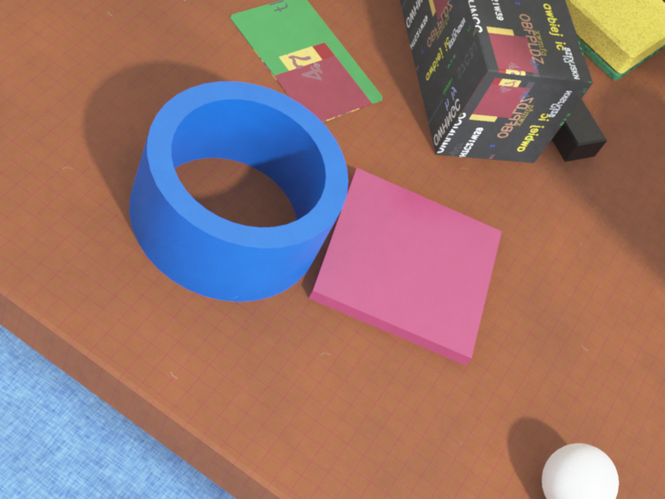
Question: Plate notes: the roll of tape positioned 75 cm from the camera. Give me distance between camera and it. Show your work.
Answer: Depth ~ 75.0 cm (as stated)
So the depth is 75.0 cm.
